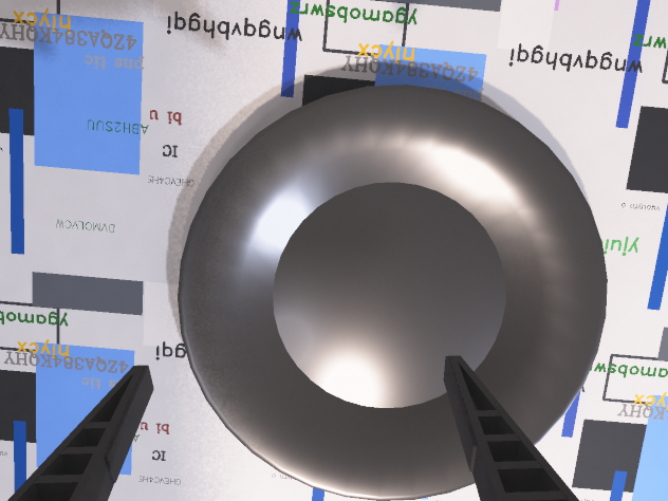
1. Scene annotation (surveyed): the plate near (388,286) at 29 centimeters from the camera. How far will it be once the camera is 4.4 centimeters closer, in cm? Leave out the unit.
24.6
